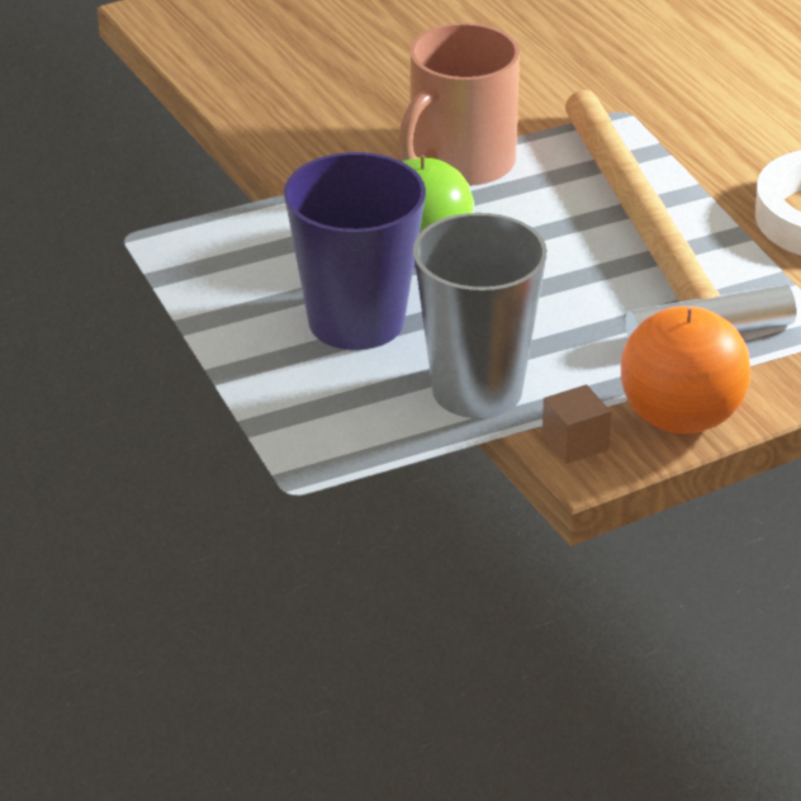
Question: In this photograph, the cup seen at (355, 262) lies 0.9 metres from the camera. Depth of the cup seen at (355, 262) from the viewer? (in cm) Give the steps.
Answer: Distance from the camera ≈ 90.0 cm (from the question)
There's nothing to calculate: the depth is 90.0 cm.
